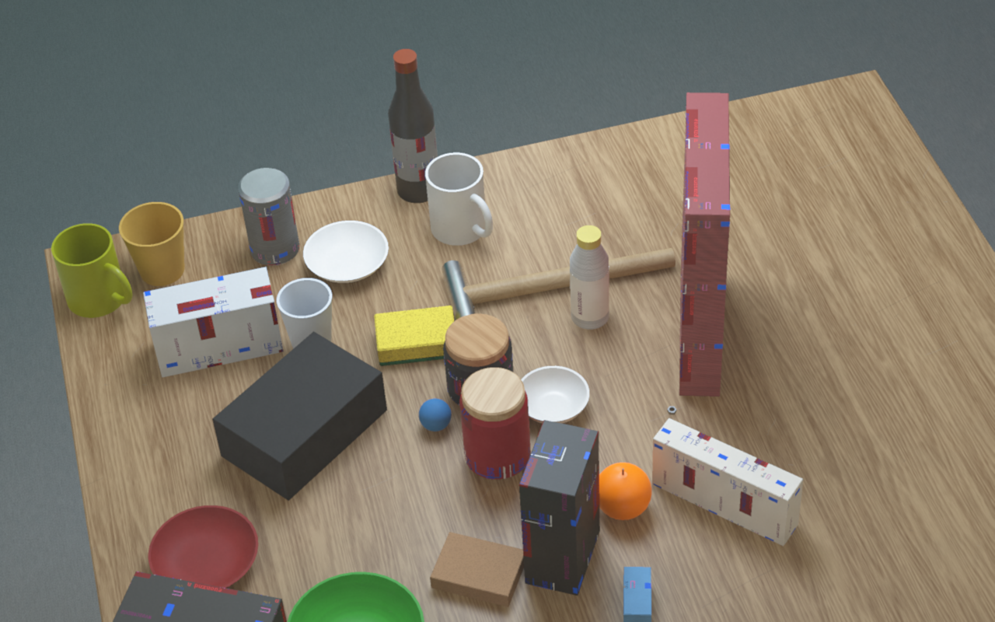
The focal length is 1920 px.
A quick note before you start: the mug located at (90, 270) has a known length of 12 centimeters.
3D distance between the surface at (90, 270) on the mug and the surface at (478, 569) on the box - 65 centimeters
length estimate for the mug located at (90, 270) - 12 centimeters
